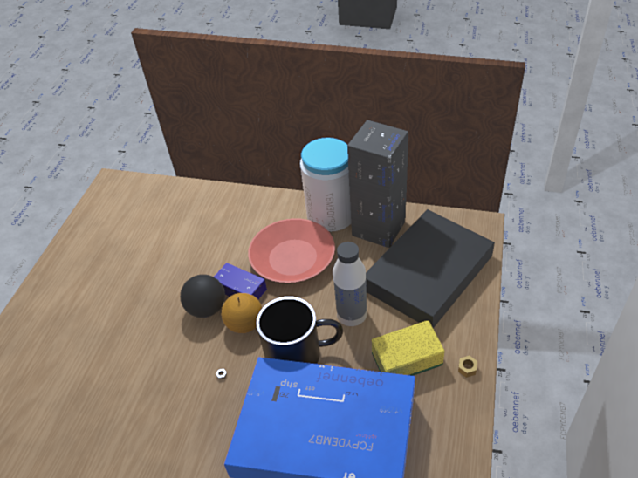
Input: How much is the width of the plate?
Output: ~5.5in
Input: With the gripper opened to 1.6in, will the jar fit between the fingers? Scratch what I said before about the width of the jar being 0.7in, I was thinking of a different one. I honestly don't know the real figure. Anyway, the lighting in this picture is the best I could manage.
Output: no
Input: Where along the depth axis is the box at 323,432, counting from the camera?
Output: ~32.1in
